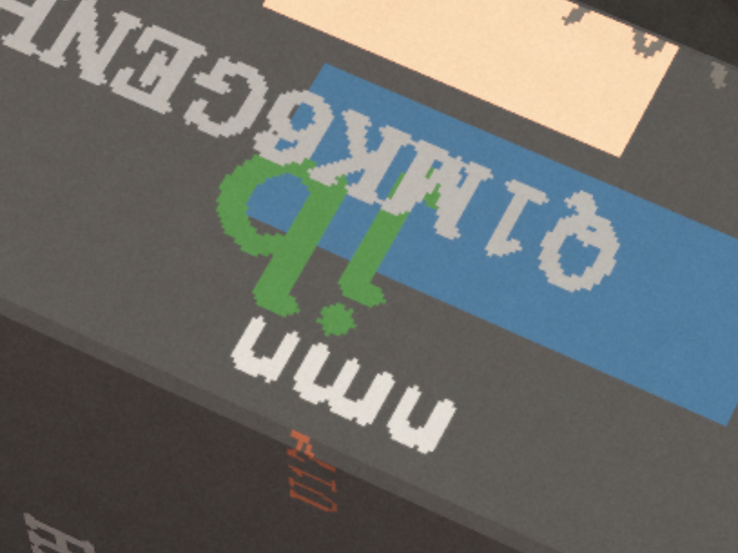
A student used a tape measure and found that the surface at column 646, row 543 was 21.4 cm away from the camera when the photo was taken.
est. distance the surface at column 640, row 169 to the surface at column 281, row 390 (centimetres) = 2.9
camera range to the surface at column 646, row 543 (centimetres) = 21.4
